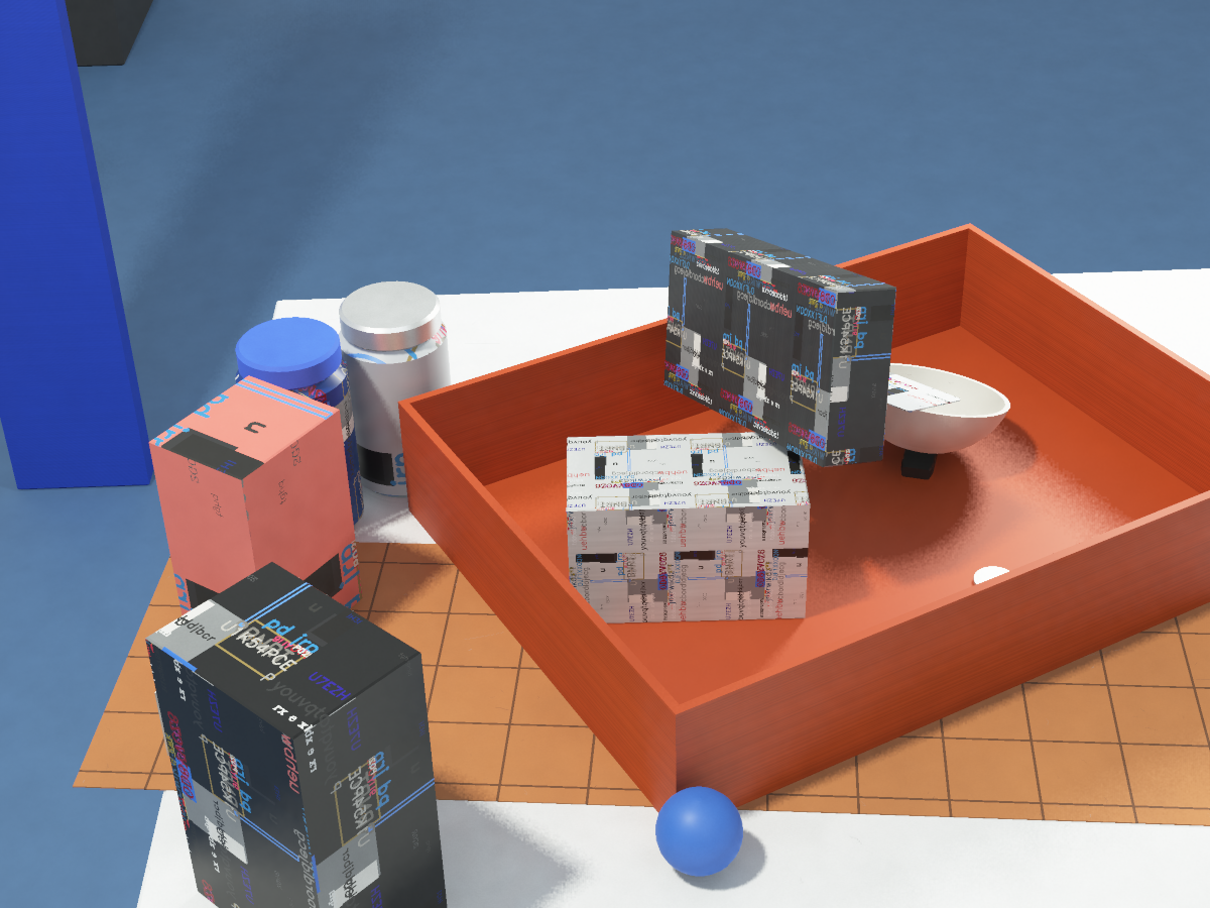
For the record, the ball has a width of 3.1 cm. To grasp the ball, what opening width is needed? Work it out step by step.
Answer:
True size ≈ 3.1 cm (as stated)
There's nothing to calculate: the width is 3.1 cm.
